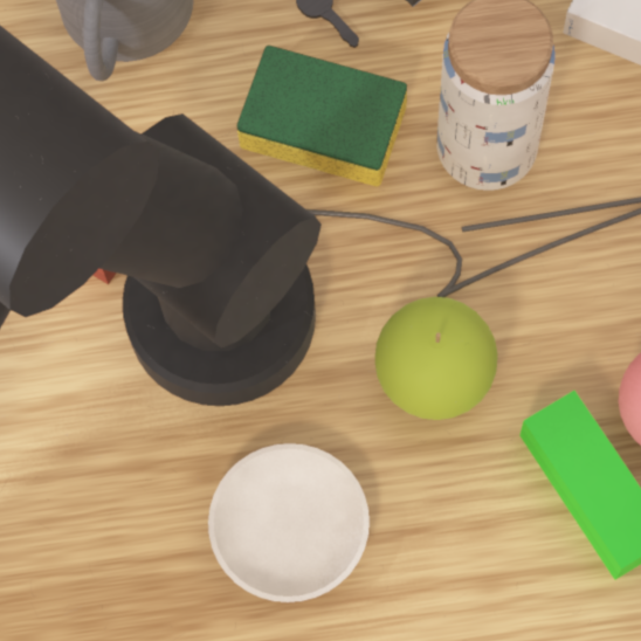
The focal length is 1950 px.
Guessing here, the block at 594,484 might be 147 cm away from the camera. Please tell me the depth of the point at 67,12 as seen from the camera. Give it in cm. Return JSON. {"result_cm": 117}
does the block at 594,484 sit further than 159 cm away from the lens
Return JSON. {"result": false}
